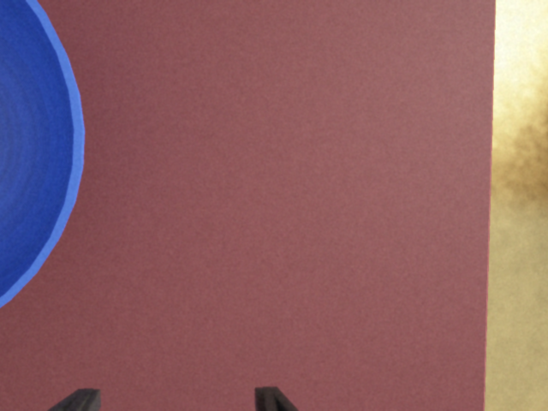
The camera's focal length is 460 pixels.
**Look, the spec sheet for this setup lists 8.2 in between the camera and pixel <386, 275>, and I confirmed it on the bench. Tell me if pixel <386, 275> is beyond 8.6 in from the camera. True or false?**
false

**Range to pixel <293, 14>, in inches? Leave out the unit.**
7.6

